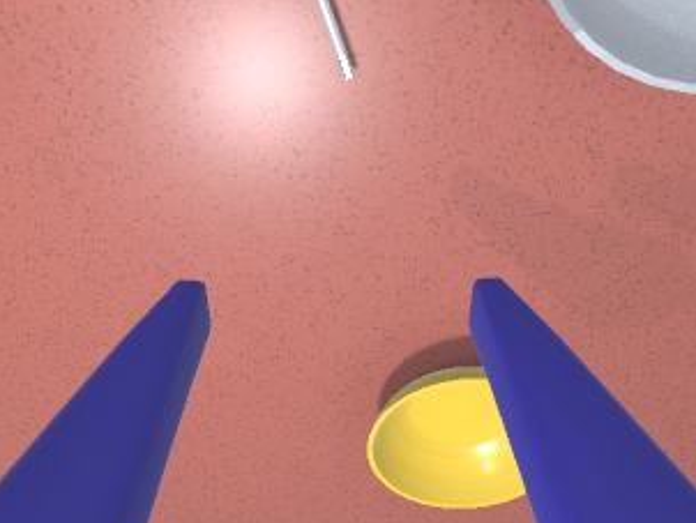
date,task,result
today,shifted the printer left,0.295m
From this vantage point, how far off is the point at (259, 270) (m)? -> roughly 0.292 metres
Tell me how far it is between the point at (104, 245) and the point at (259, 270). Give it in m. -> roughly 0.081 metres
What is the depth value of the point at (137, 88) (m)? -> roughly 0.234 metres
